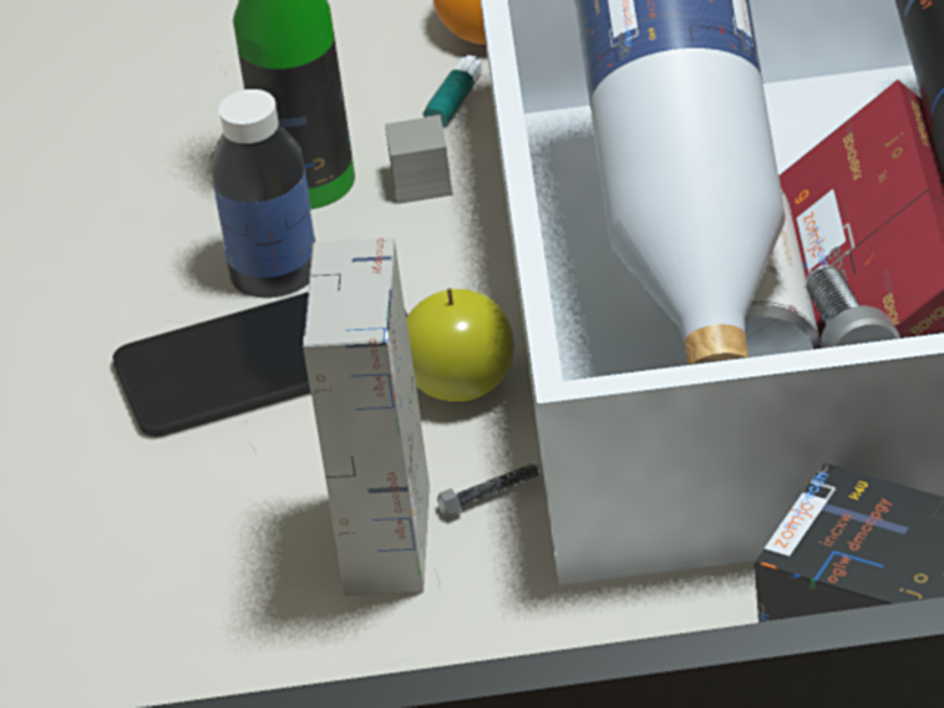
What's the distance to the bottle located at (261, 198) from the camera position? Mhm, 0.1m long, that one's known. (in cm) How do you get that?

True size = 10.0 cm (given)
Edge pixels: (244, 90), (278, 297)
Size in pixels = √((278 - 244)² + (297 - 90)²) = 210 px
Focal length ≈ 3960 px
Depth = focal length · true size / size in pixels = 3960 · 10.0 / 210 = 188.6 cm
